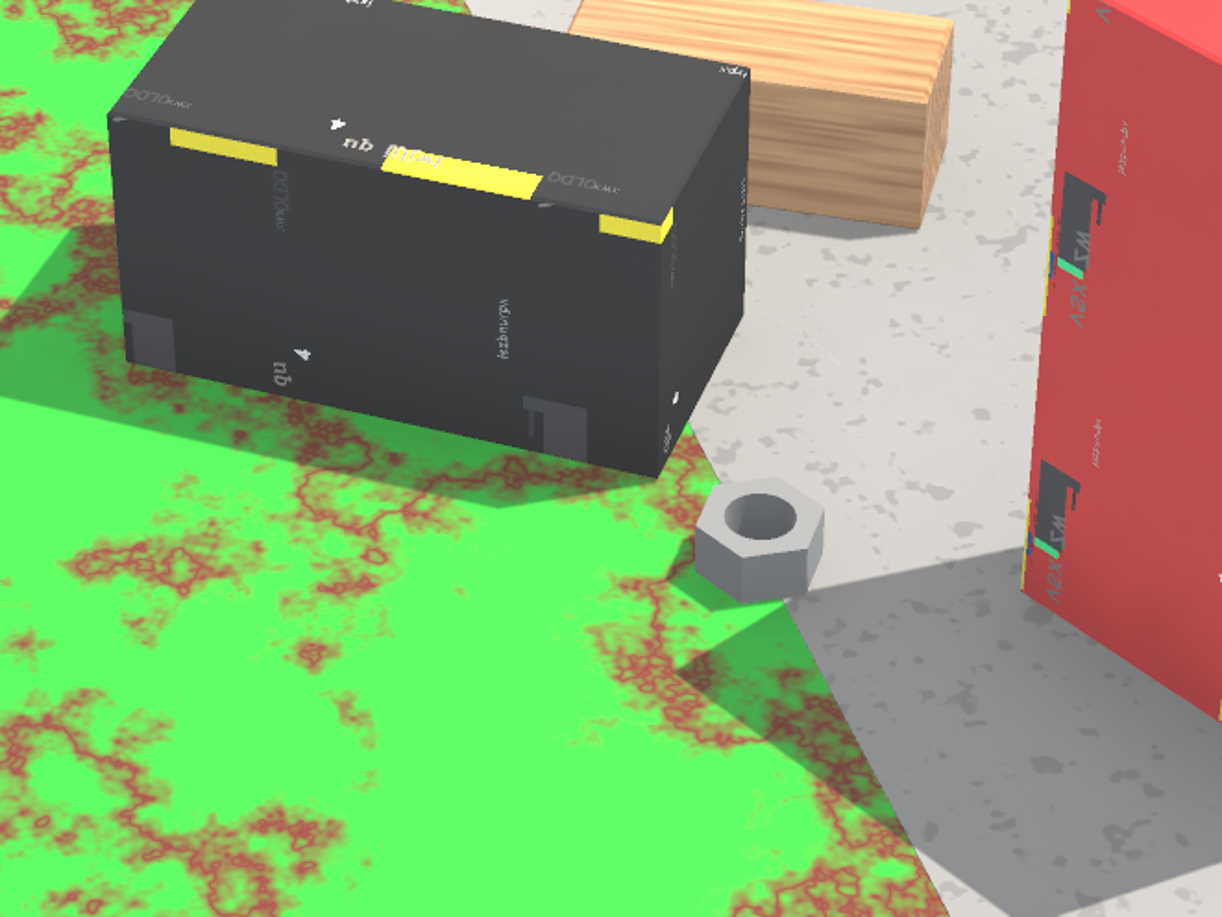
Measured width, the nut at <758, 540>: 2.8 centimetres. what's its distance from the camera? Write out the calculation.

True size ≈ 2.8 cm (given)
Opposite edges: (696, 540), (821, 540)
Size in pixels = 821 - 696 = 125 px
Focal length ≈ 4160 px
Distance from the camera = focal length × true size / size in pixels = 4160 × 2.8 / 125 = 93.2 cm
